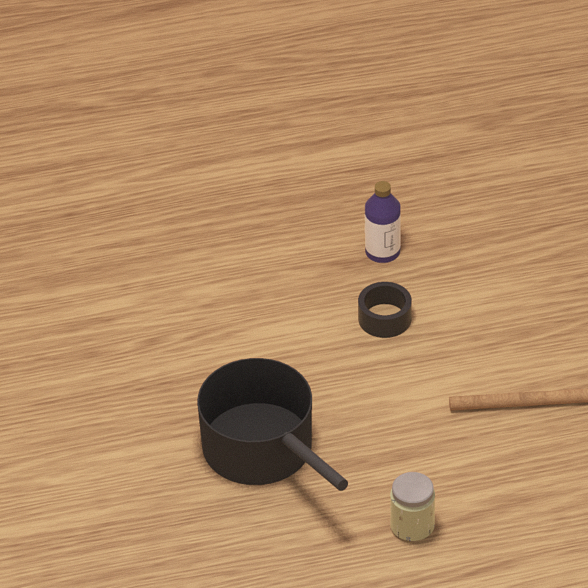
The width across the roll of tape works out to 10 cm.
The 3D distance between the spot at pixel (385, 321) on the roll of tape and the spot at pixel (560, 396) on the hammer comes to 35 cm.
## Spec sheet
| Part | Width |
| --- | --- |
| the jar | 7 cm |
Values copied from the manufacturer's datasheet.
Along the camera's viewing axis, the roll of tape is 470 cm out.
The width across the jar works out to 7 cm.
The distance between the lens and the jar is 434 cm.
